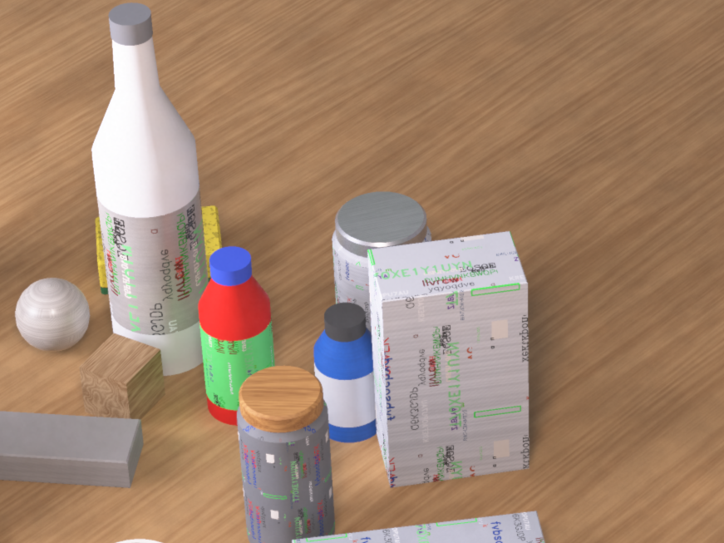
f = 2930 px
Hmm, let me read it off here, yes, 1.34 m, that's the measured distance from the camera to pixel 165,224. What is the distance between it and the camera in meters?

1.34

